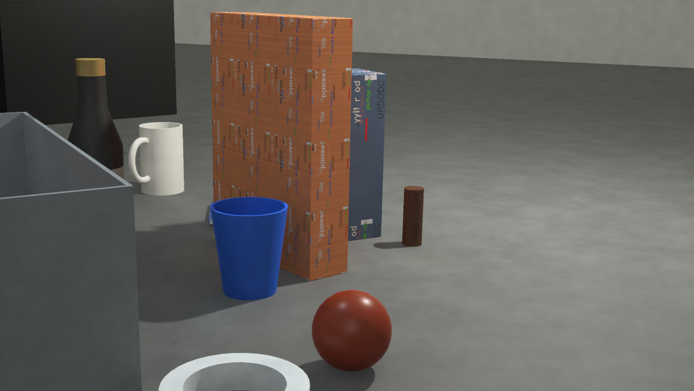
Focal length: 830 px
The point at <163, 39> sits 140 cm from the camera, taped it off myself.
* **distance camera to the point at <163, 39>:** 140 cm
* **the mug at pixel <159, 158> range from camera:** 121 cm
